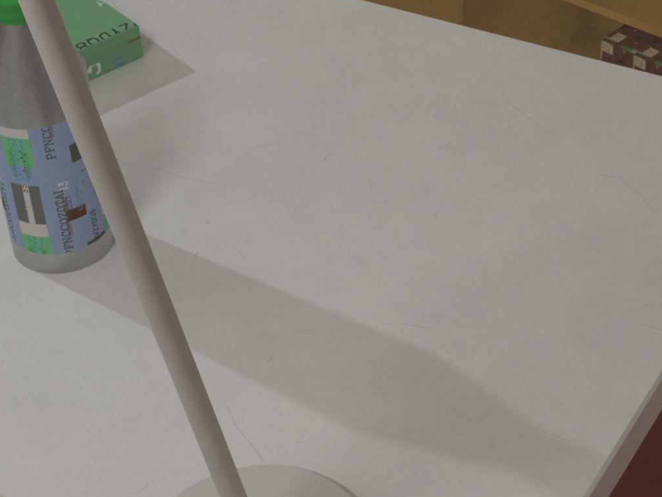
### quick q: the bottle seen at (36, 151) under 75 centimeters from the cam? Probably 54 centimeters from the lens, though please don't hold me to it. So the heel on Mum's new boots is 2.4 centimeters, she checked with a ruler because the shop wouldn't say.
no

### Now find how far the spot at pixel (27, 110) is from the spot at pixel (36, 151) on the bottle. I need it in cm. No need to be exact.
approximately 3 centimeters

